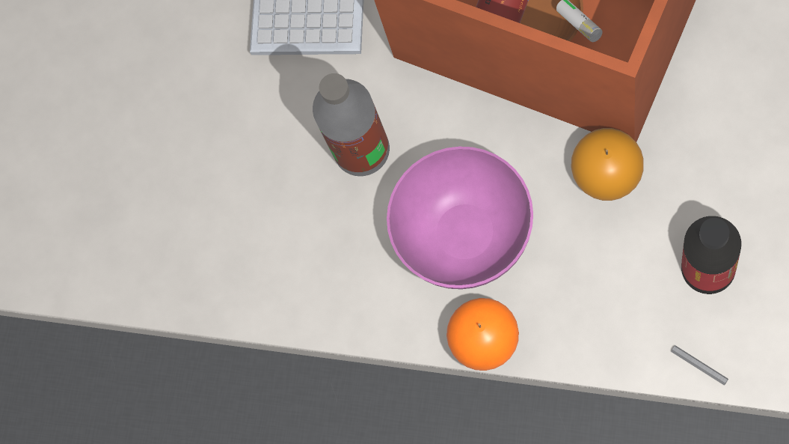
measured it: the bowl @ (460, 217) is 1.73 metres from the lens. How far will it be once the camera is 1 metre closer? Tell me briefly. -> Going by the figure you gave, it's 0.73 metres.
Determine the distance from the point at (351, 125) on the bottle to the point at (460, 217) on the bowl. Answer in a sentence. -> In the real scene, the point at (351, 125) on the bottle and the point at (460, 217) on the bowl are separated by 0.17 metres, point to point.
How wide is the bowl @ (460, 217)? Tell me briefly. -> Width-wise, the bowl @ (460, 217) comes in at 0.14 metres.
